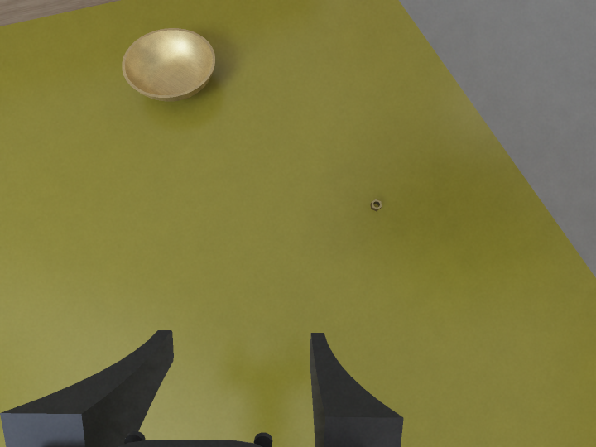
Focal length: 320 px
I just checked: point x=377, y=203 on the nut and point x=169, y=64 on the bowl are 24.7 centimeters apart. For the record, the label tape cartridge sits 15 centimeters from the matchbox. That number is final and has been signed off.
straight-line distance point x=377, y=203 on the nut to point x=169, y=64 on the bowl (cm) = 24.7
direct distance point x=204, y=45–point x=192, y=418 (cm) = 31.7
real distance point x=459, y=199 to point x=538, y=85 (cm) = 126.6
